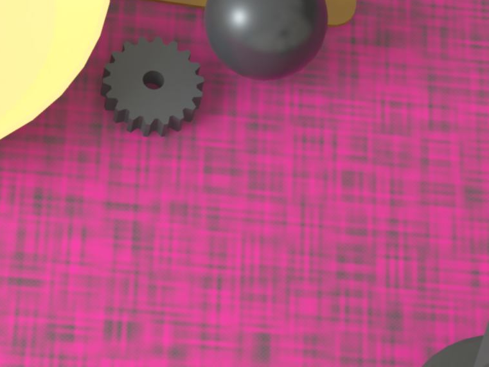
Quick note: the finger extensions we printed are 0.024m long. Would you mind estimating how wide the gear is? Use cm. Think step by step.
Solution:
Depth: about 119.7 cm
Edge pixels: (103, 71), (199, 102)
Apparent span = sqrt((199 - 103)^2 + (102 - 71)^2) = 101 px
Focal length: about 2220 px
True span = depth * apparent span / focal length = 119.7 * 101 / 2220 = 5.4 cm
